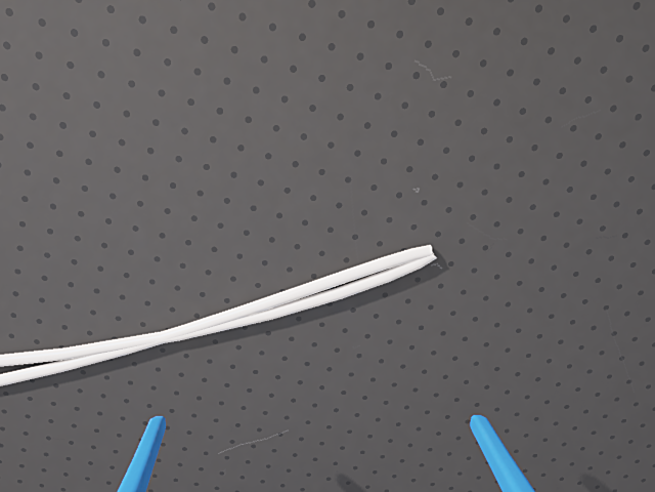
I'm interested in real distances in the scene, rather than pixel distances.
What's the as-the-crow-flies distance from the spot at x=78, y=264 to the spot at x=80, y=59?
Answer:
about 0.061 m
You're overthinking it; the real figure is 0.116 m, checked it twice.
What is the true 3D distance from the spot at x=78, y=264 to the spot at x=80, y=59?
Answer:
0.116 m
